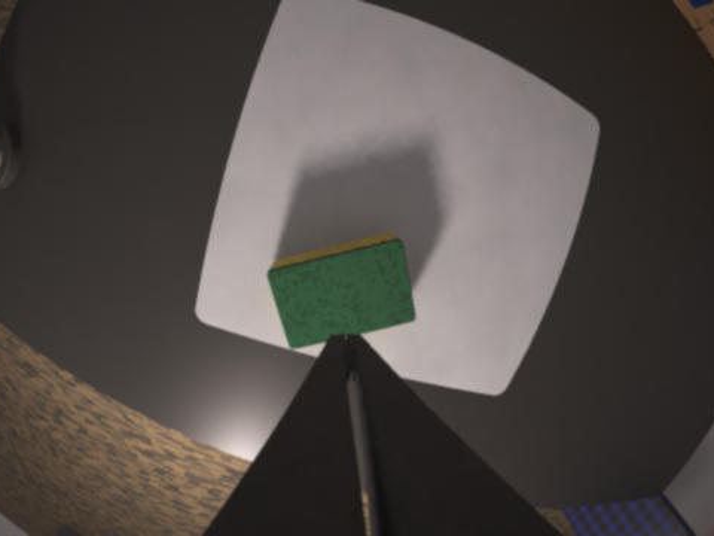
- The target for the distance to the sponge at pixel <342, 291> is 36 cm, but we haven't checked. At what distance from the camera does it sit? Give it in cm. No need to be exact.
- 27 cm
